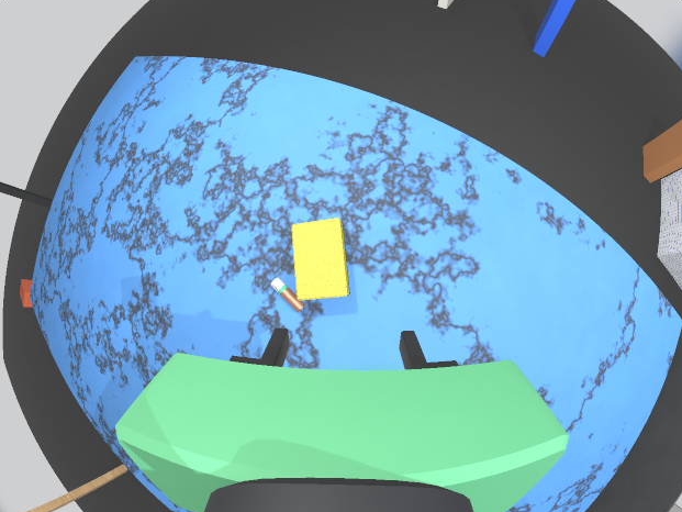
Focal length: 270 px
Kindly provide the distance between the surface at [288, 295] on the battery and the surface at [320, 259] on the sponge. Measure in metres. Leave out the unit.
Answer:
0.062
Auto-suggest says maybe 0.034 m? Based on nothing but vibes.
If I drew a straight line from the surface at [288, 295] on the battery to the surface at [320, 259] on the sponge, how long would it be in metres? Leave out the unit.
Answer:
0.062
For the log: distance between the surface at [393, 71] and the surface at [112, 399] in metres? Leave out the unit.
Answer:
1.523
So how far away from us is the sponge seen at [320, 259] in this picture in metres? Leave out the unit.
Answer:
0.301
